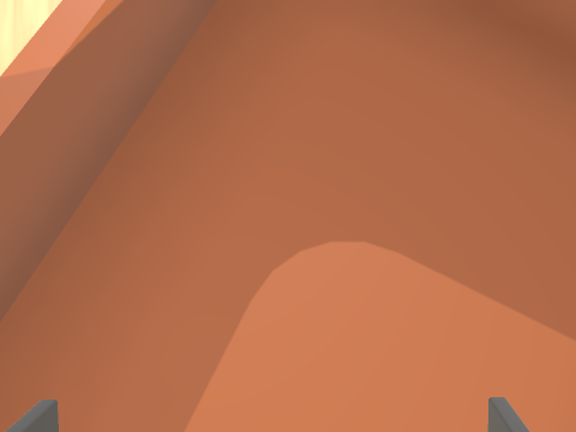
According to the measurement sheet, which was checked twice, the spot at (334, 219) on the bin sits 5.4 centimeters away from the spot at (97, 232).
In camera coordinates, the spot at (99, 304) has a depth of 13.7 centimeters.
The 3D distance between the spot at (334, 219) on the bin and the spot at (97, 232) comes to 5.4 centimeters.
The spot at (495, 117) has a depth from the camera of 16.8 centimeters.
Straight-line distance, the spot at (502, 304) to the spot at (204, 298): 7.1 centimeters.
